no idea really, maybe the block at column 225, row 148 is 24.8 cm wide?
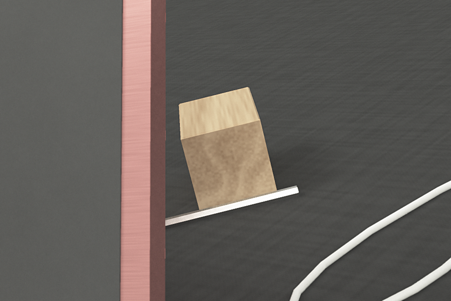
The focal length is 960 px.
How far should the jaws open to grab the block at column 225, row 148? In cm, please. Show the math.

Depth ~ 46.8 cm
Edges: (185, 157), (264, 138)
Size in the image = sqrt((264 - 185)**2 + (157 - 138)**2) = 81 px
Physical size = depth * size in the image / focal length = 46.8 * 81 / 960 = 3.9 cm
